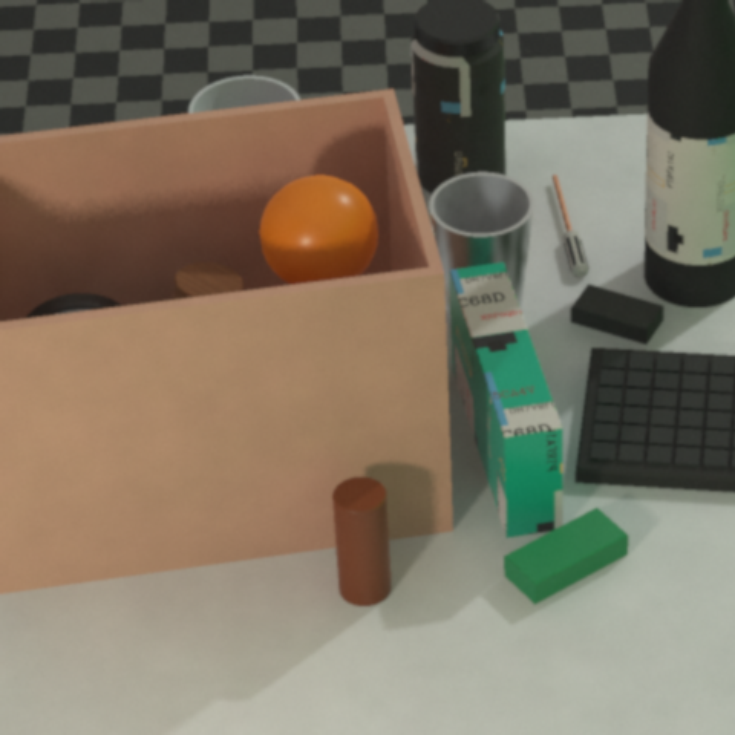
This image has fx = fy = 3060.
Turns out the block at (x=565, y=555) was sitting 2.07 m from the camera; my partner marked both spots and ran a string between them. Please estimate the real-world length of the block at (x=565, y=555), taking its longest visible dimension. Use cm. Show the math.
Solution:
Distance = 207.0 cm (your figure)
Opposite edges: (514, 583), (619, 527)
Size in pixels = √((619 - 514)² + (583 - 527)²) = 119 px
True size = distance × size in pixels / focal length = 207.0 × 119 / 3060 = 8.1 cm
